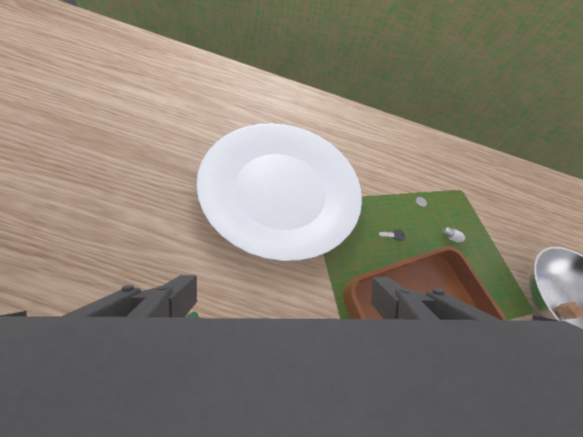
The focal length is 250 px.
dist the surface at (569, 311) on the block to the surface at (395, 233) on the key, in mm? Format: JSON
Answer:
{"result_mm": 289}
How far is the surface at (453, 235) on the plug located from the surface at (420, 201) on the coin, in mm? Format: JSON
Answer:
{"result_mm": 81}
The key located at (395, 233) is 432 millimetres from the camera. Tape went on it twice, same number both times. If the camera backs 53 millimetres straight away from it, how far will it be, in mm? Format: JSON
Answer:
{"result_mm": 485}
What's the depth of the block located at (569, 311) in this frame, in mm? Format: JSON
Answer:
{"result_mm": 401}
